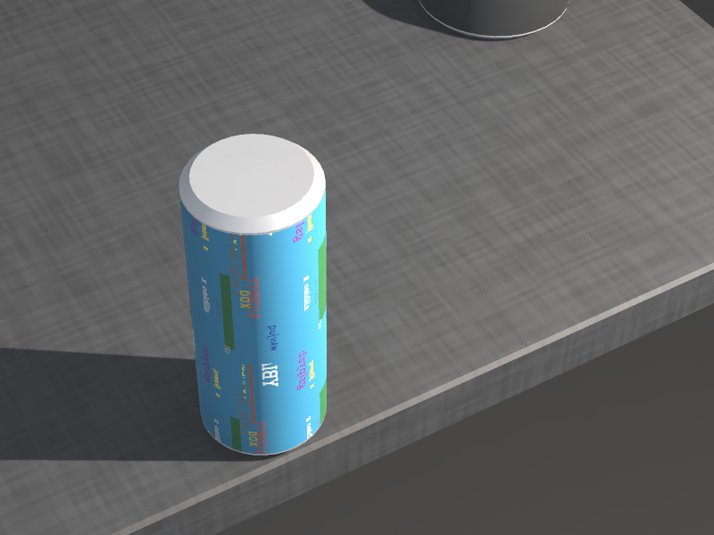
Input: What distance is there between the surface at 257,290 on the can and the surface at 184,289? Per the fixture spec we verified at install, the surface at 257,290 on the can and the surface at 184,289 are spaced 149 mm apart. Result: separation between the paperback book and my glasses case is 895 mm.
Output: From what you told me, 149 mm.
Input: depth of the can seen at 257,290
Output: 573 mm.
